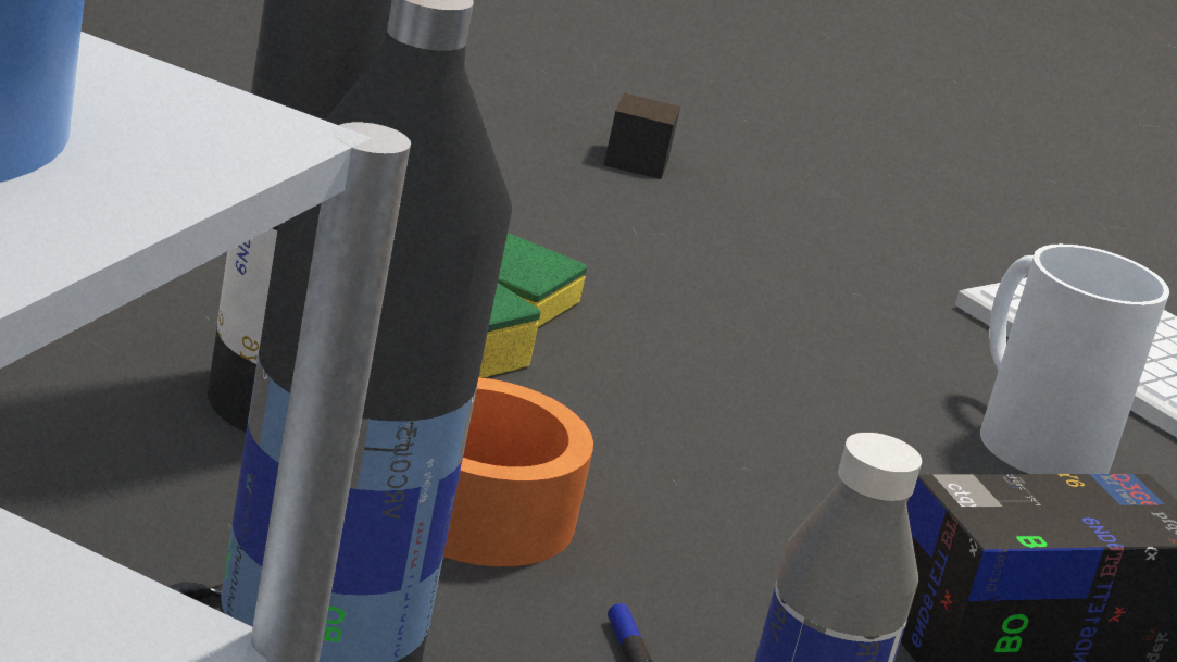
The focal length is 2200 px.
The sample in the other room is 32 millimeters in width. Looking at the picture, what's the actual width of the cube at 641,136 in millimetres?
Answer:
about 43 millimeters
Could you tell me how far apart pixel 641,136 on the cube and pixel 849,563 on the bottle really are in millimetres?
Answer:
about 719 millimeters
